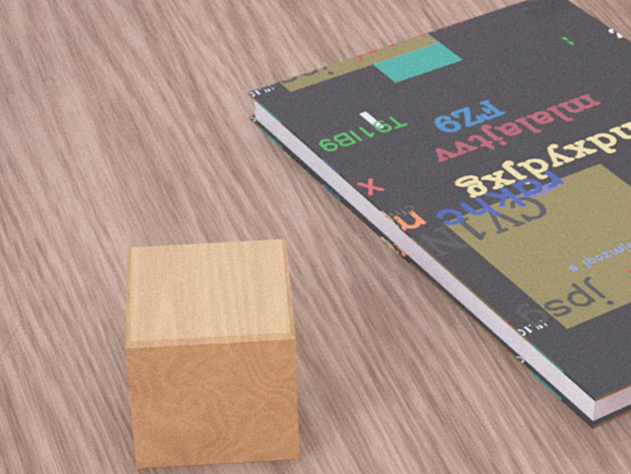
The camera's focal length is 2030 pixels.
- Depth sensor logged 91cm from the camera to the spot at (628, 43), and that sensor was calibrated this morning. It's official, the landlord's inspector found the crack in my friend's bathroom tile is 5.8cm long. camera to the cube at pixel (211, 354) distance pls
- The depth is 67.8cm.
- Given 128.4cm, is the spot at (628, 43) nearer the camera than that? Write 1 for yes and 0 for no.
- 1
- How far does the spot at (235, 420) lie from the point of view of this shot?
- It's 69.5cm away.
